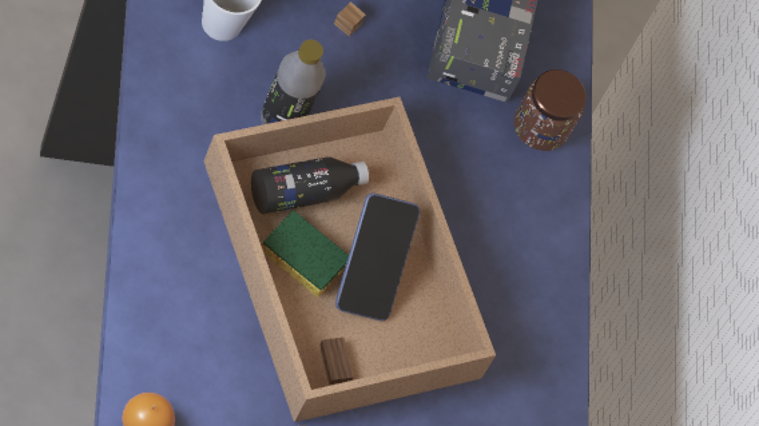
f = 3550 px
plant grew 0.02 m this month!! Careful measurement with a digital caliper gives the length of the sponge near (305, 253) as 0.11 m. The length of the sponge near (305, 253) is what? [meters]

0.11 m

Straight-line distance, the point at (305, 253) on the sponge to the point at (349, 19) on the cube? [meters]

about 0.4 m

